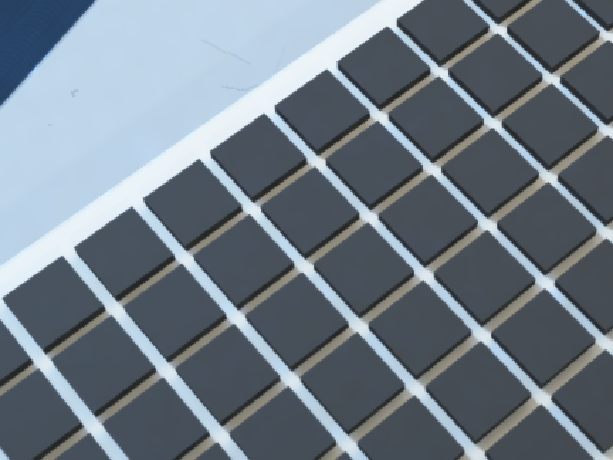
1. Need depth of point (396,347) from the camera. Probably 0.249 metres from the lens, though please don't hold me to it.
0.309 metres
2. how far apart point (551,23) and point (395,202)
0.062 metres
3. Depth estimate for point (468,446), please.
0.301 metres
